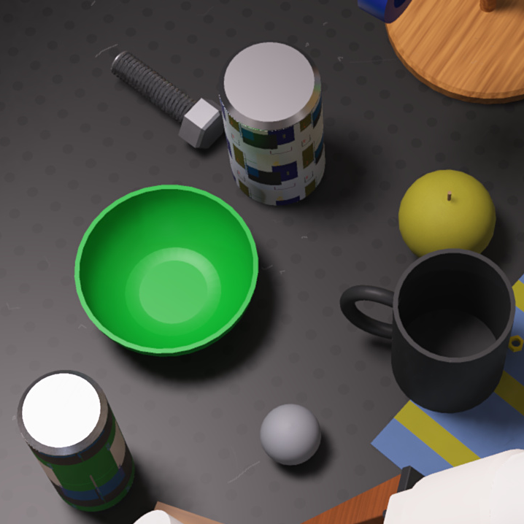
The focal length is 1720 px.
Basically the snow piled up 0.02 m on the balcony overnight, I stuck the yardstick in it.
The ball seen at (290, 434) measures 0.039 m across.
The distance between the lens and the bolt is 1.213 m.
